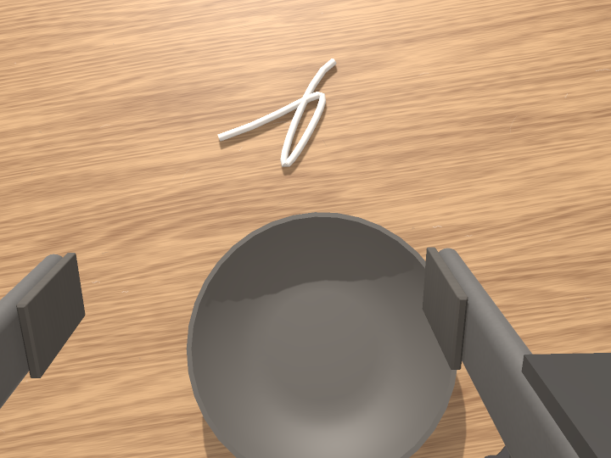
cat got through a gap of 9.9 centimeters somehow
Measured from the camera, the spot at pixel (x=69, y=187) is 39.5 centimeters away.
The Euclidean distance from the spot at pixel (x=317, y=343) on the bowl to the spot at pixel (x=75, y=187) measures 20.1 centimeters.
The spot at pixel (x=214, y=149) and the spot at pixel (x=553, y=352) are 26.1 centimeters apart.
